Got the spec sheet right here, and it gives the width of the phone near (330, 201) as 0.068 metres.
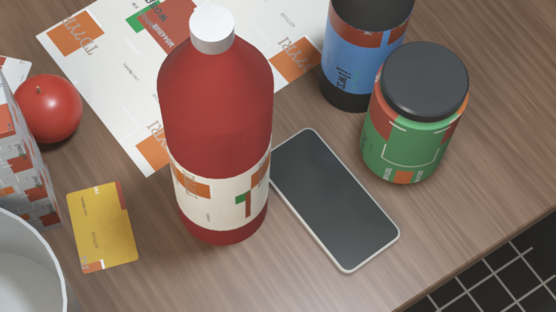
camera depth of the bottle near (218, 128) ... 0.595 metres
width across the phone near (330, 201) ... 0.068 metres
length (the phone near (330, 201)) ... 0.139 metres
